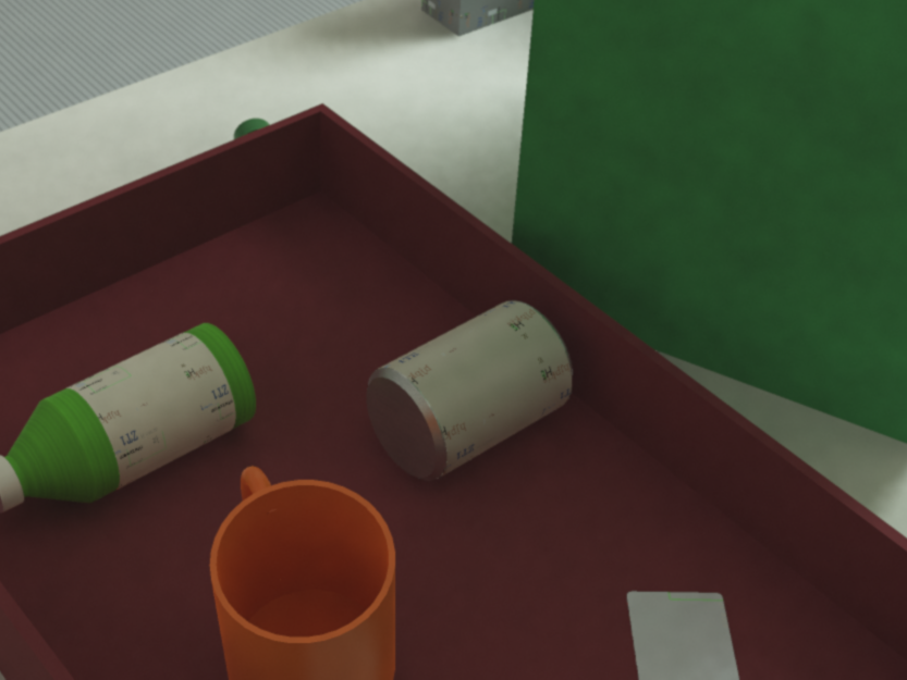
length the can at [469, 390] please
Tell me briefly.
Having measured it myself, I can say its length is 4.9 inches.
Using the given value, 4.9 inches.

